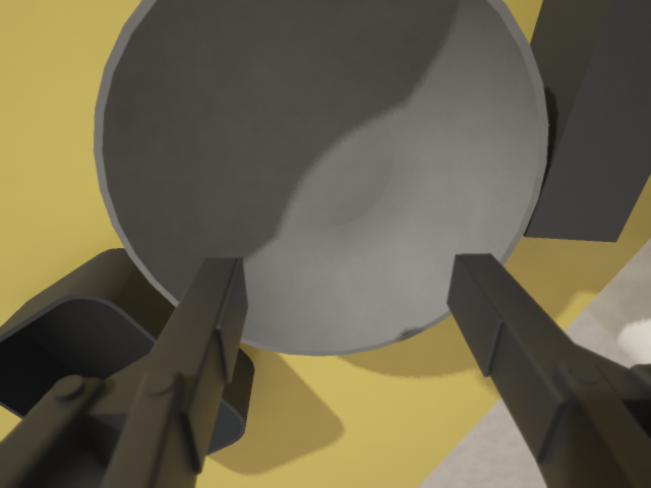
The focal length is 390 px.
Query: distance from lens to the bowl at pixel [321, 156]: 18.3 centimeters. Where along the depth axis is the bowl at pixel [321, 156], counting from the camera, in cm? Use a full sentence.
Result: The bowl at pixel [321, 156] is at a depth of 18.3 centimeters.
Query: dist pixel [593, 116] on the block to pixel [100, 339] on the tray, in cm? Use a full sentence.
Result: As the crow flies, pixel [593, 116] on the block to pixel [100, 339] on the tray is 26.8 centimeters.
